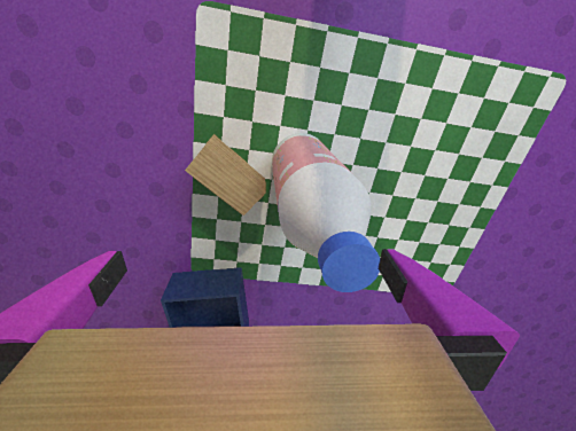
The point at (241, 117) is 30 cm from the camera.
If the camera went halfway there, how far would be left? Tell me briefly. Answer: Going by the figure you gave, it's 15 cm.
